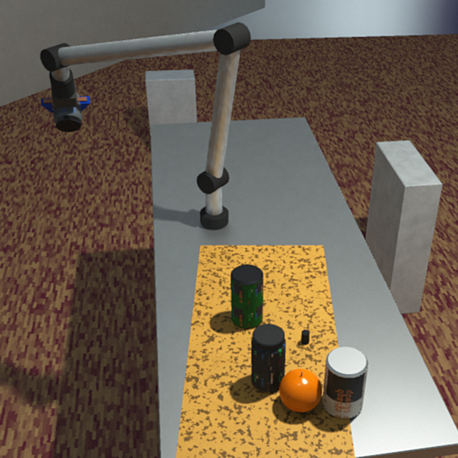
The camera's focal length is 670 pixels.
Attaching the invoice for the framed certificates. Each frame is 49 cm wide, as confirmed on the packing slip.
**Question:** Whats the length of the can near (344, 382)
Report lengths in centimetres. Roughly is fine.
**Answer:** roughly 13 cm

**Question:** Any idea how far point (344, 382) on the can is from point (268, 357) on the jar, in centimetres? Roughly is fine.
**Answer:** roughly 14 cm

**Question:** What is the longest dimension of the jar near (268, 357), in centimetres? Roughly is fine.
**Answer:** roughly 13 cm

